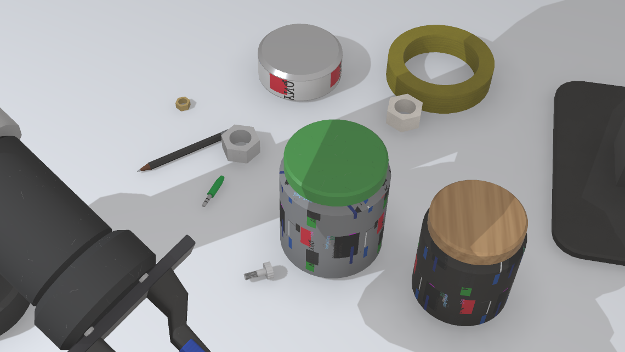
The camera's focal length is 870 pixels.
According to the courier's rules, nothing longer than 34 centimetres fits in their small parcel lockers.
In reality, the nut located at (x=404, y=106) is 3 centimetres wide.
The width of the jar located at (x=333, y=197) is 8 centimetres.
